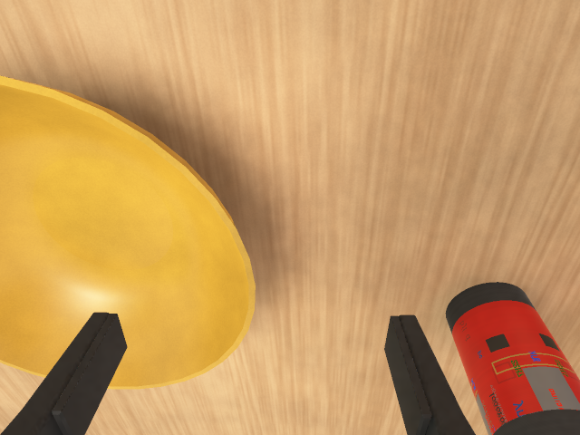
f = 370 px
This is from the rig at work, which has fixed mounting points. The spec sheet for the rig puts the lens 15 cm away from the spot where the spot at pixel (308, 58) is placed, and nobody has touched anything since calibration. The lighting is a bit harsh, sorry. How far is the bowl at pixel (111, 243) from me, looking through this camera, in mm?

208mm

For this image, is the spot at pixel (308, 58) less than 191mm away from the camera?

yes

